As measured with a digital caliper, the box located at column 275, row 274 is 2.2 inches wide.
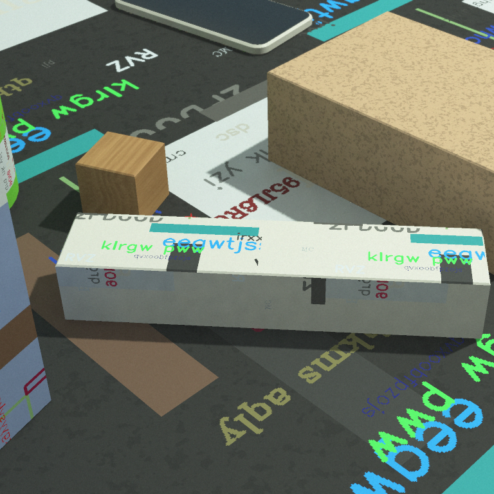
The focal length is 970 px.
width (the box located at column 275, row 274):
2.2 inches.
